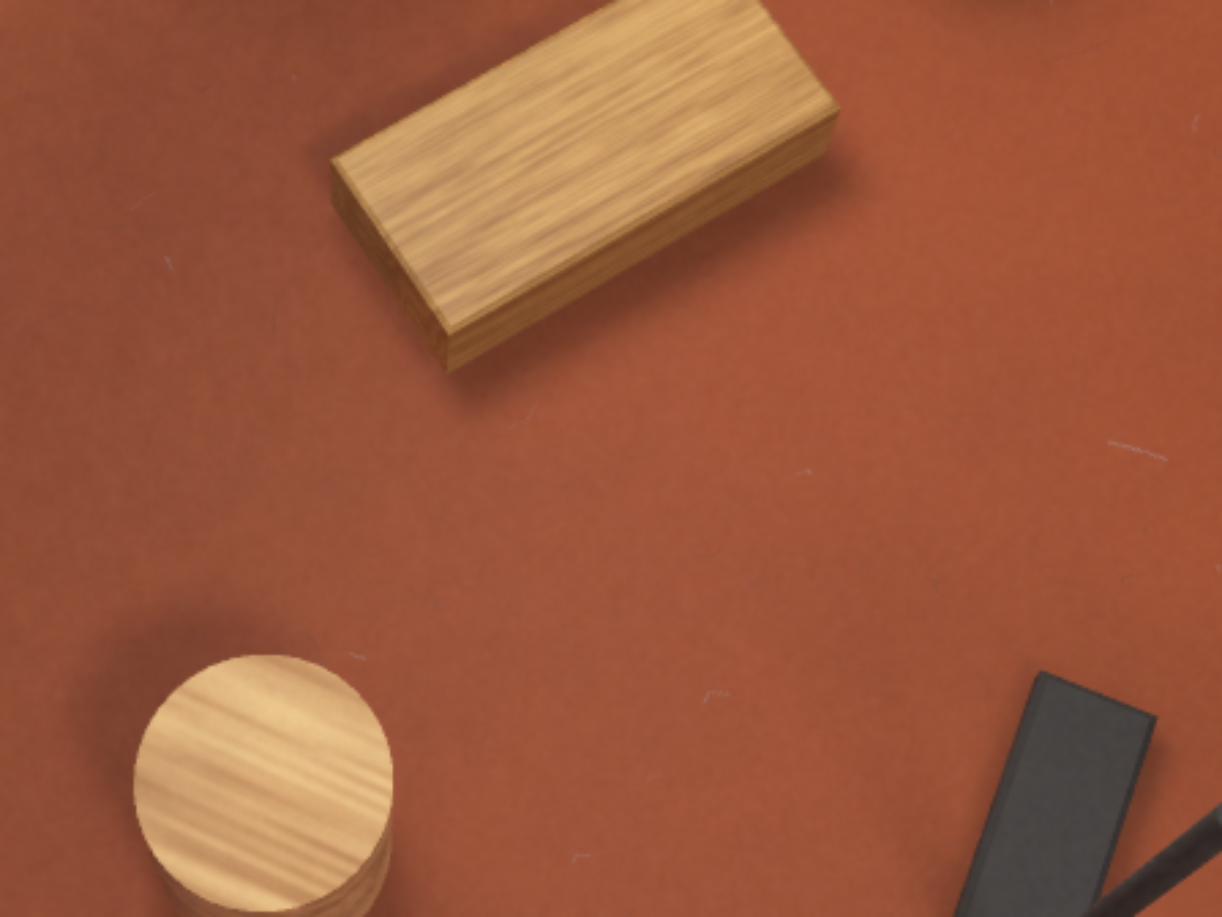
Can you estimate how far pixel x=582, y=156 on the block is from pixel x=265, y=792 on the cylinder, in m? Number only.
0.191
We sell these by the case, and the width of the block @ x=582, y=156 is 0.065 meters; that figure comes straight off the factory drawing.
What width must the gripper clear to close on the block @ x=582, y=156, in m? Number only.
0.065
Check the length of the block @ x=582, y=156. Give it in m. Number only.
0.129
